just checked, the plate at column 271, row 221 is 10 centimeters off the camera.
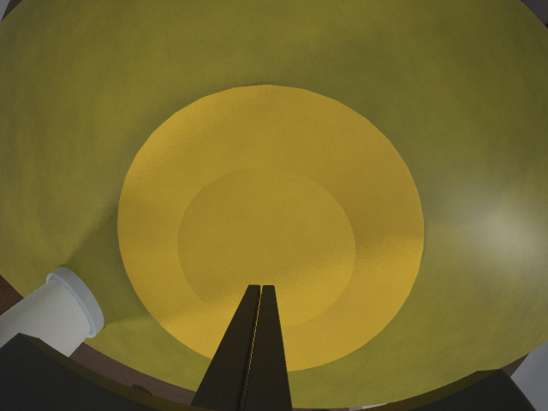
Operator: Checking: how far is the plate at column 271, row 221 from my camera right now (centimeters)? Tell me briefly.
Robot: Using the given value, 10 centimeters.
